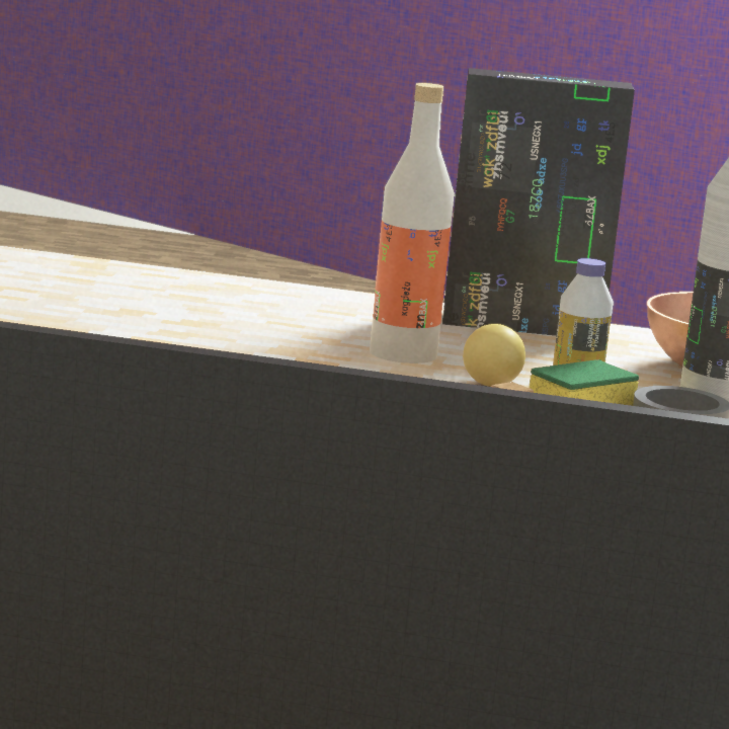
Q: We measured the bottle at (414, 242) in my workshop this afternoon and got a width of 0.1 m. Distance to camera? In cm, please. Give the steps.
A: Real size = 10.0 cm (given)
Endpoints: (382, 219), (450, 226)
Size in pixels = √((450 − 382)² + (226 − 219)²) = 68 px
Focal length ≈ 2040 px
Distance = focal length × real size / size in pixels = 2040 × 10.0 / 68 = 300.0 cm
